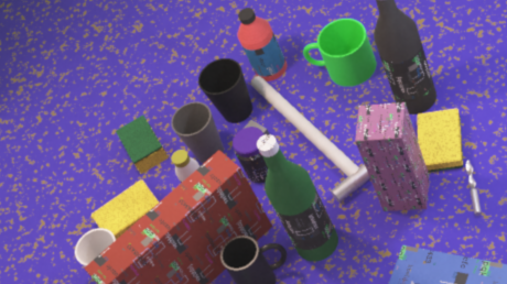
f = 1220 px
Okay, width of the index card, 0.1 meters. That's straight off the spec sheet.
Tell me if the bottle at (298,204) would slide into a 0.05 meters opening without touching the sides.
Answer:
No.
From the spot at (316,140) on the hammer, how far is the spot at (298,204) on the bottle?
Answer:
Roughly 0.28 meters.
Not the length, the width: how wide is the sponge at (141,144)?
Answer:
Roughly 0.06 meters.
